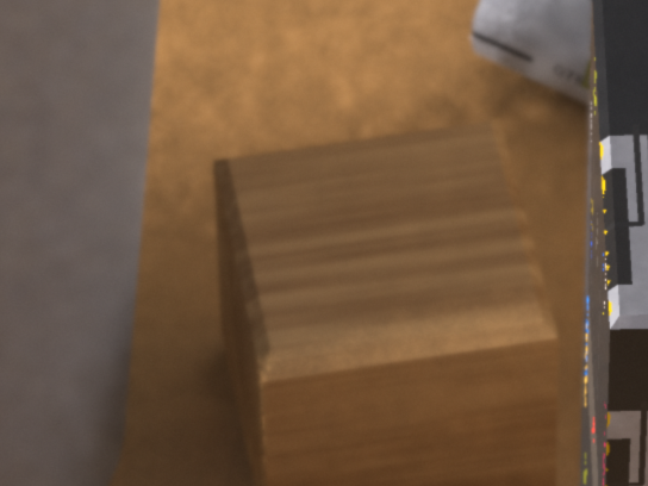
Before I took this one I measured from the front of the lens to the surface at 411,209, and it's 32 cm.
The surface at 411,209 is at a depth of 32 cm.
